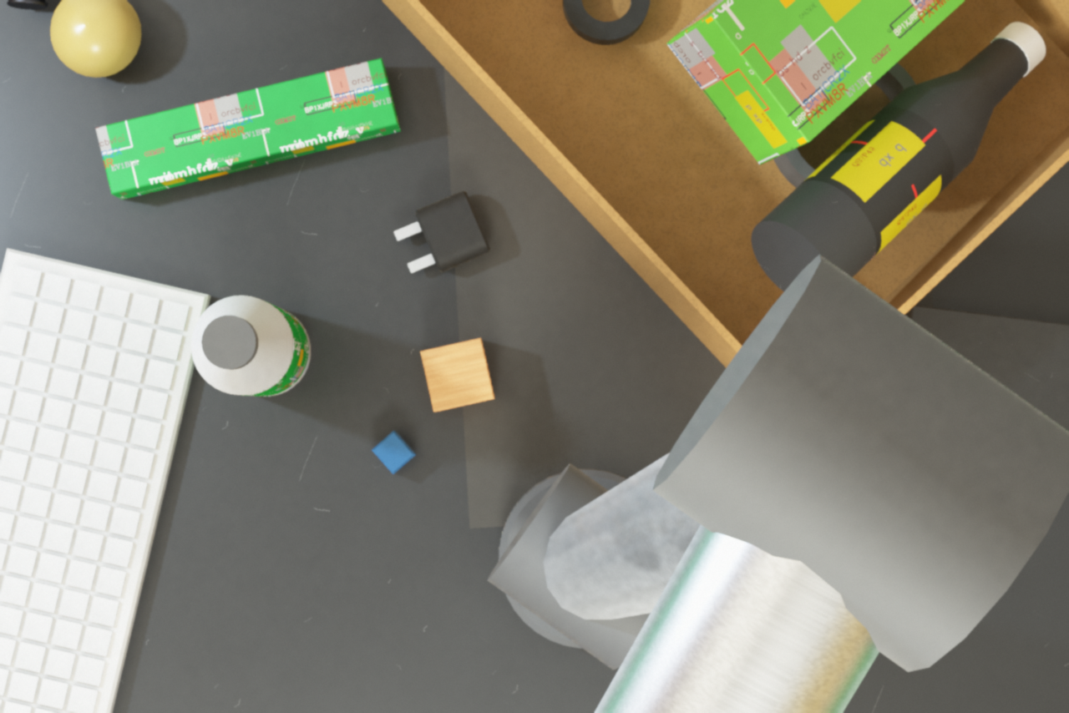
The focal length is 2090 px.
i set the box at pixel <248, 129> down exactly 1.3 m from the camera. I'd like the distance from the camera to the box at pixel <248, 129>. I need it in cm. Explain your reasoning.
Depth = 130.0 cm, as given
Answer: 130.0 cm
